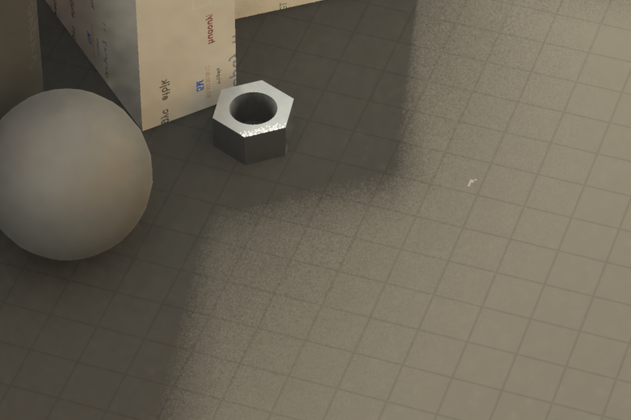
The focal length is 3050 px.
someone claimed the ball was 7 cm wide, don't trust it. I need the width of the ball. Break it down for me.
Depth ≈ 99.8 cm
Endpoints: (6, 234), (127, 114)
Size in pixels = sqrt((127 - 6)^2 + (234 - 114)^2) = 170 px
Physical size = depth * size in pixels / focal length = 99.8 * 170 / 3050 = 5.6 cm
